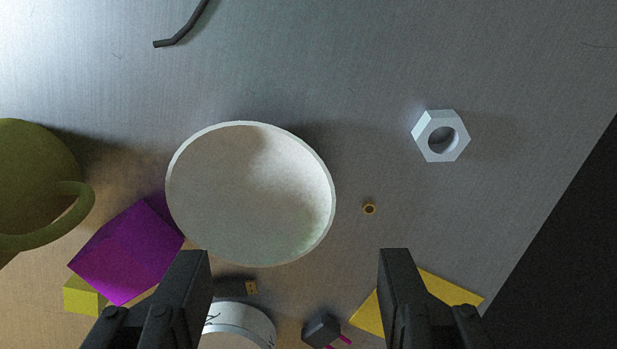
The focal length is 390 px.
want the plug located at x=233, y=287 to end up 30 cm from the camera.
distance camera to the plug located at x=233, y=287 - 34.8 cm
